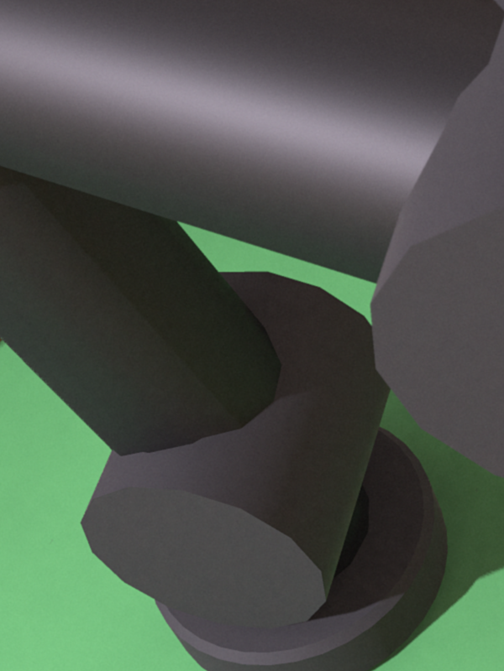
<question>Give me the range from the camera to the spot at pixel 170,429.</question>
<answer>578 mm</answer>
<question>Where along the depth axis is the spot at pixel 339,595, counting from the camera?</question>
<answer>650 mm</answer>
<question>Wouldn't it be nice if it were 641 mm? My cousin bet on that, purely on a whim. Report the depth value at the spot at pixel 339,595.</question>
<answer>650 mm</answer>
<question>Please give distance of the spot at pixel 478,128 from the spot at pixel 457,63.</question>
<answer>27 mm</answer>
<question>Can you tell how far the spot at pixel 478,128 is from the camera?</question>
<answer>328 mm</answer>
